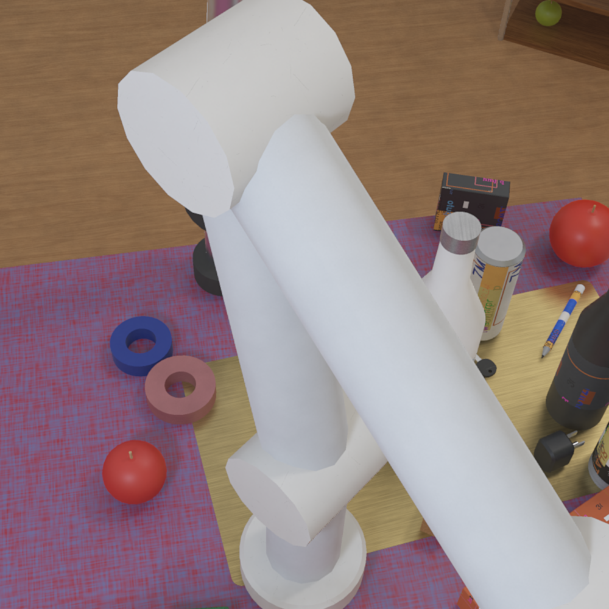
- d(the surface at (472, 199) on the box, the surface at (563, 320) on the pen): 16.8 cm
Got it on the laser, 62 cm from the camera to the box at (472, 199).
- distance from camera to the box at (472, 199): 62 cm
